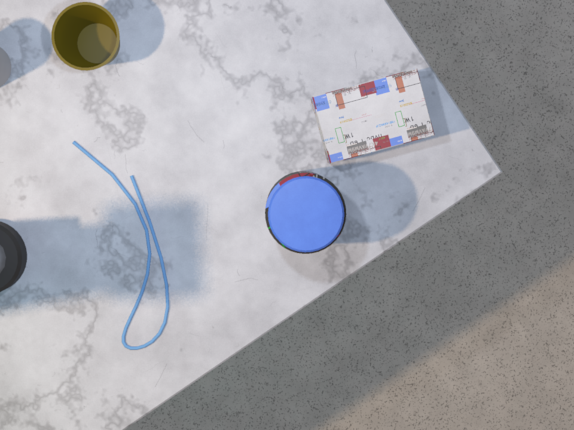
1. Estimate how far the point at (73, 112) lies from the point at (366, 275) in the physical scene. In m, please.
1.037 m.
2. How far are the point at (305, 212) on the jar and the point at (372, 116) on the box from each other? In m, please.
0.142 m.
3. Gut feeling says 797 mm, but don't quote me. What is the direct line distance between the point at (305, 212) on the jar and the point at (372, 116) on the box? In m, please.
0.142 m.
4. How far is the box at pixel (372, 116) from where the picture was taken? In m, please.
1.259 m.
